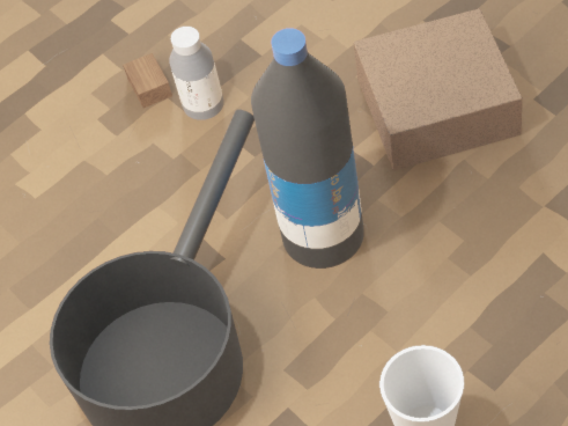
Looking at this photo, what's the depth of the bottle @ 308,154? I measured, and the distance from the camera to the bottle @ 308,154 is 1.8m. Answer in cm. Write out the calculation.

Distance = 180.0 cm (from the question)
So the depth is 180.0 cm.
